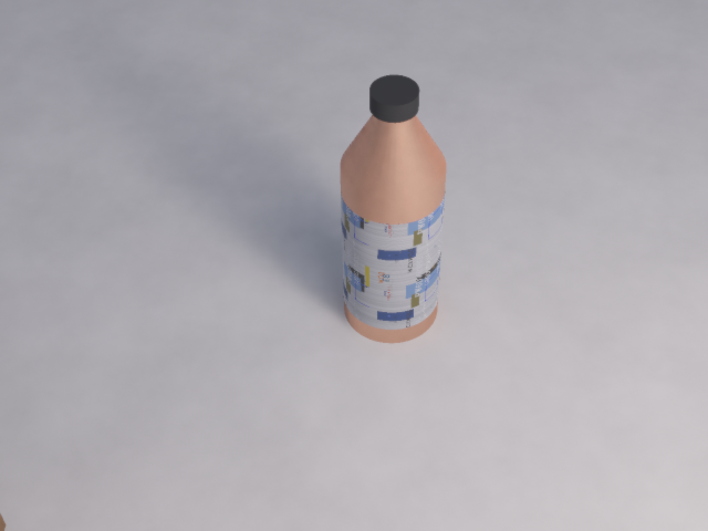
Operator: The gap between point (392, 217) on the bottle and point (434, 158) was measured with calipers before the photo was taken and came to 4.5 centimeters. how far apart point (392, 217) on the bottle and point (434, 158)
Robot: 4.5 centimeters
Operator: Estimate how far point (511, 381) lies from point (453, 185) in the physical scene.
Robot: 20.1 centimeters
